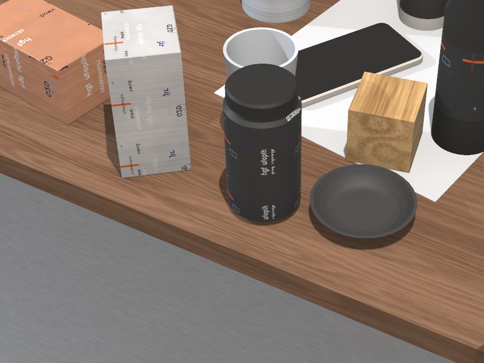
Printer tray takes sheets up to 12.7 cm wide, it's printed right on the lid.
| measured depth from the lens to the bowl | 89.6 cm |
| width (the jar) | 6.2 cm |
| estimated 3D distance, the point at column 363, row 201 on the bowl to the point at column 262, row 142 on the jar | 12.7 cm |
